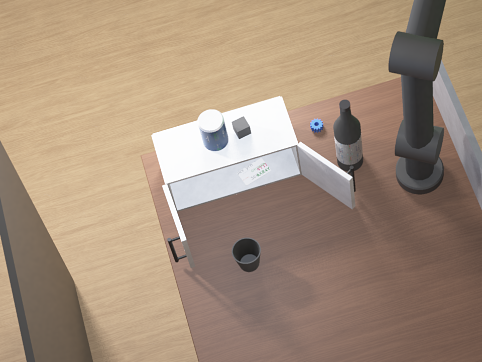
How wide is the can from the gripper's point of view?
0.07 m
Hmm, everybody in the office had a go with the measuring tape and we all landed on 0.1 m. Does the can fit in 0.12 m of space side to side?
yes
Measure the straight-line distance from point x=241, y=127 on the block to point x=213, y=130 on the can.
0.15 m
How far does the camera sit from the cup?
5.31 m
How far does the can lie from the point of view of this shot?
5.16 m
